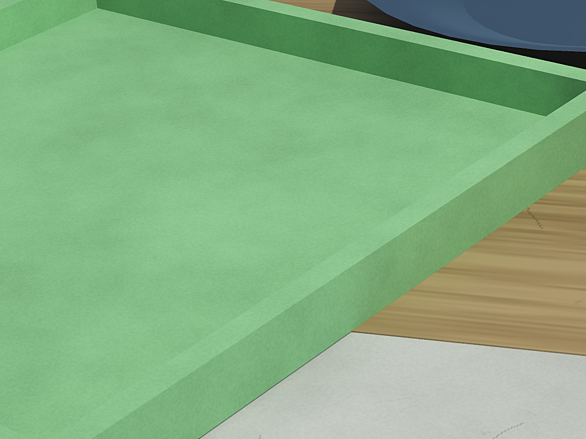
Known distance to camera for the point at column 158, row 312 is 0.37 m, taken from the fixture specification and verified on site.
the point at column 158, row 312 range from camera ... 0.37 m
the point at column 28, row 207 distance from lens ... 0.42 m
